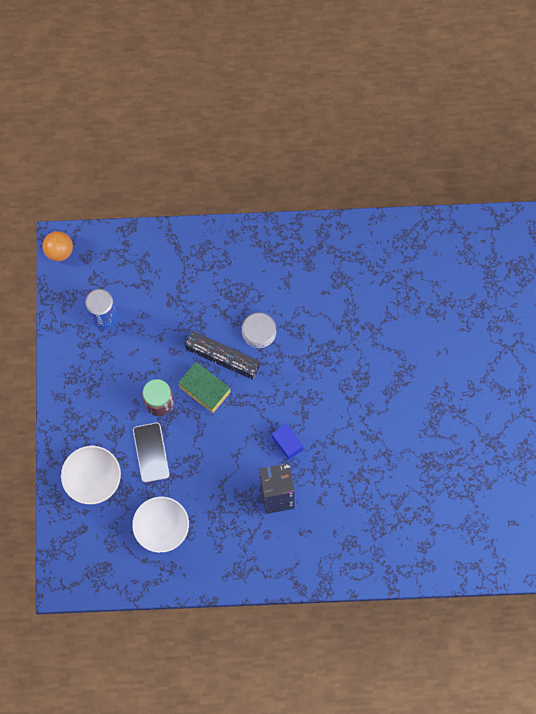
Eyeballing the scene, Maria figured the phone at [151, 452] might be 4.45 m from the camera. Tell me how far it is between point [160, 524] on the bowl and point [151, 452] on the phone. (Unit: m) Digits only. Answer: 0.18
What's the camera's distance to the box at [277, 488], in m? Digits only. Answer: 3.69
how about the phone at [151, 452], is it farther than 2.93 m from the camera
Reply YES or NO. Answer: YES.
